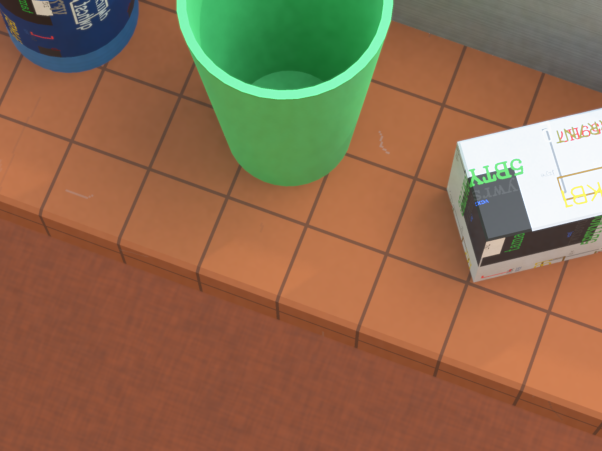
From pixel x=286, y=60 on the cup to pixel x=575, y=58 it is 107 millimetres.
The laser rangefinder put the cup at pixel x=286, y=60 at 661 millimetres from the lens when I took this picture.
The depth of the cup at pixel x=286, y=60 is 661 millimetres.
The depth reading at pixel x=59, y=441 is 1515 millimetres.
